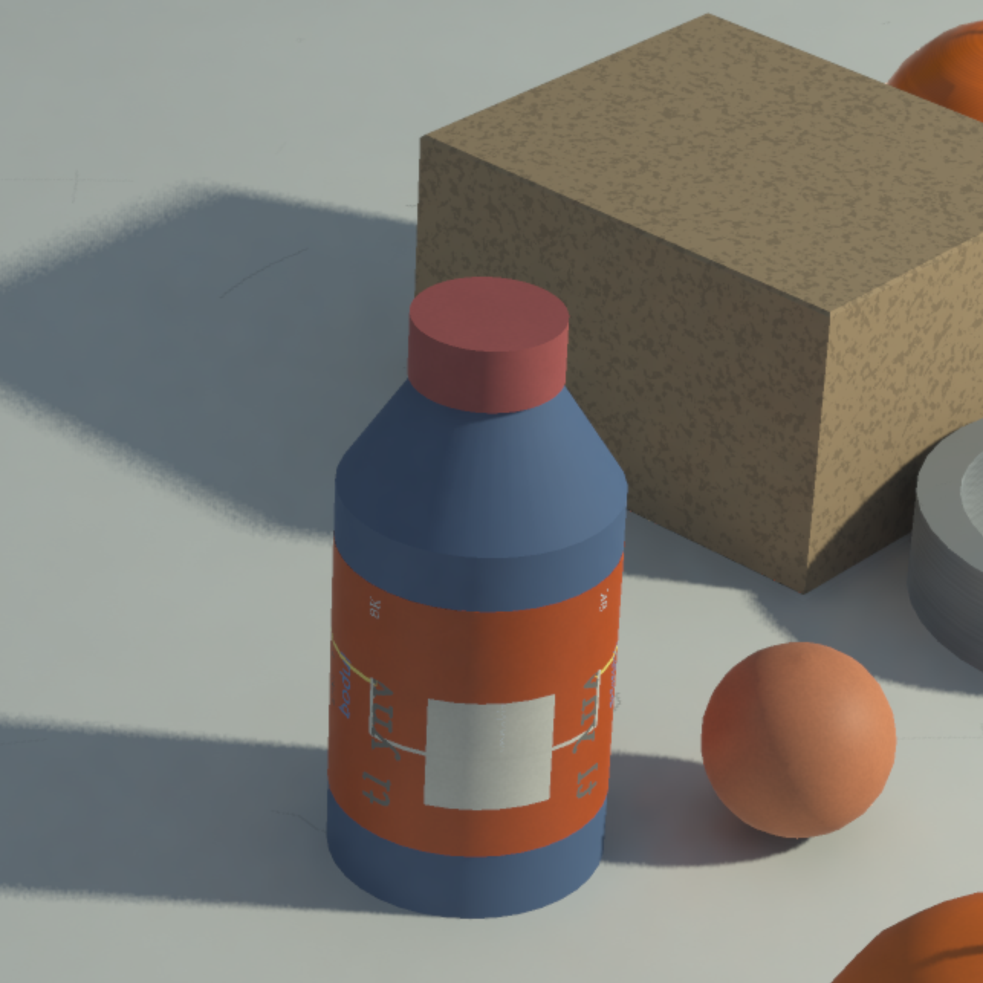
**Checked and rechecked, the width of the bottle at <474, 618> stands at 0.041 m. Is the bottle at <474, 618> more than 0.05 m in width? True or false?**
false

